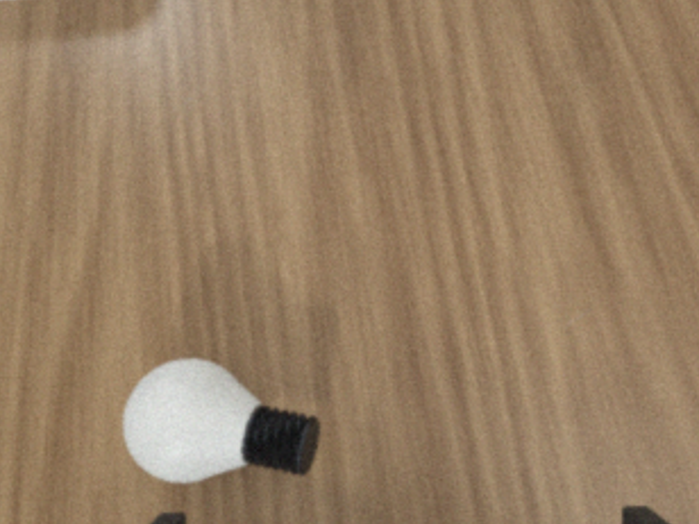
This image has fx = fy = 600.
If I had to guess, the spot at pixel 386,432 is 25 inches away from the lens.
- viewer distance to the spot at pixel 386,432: 11 inches
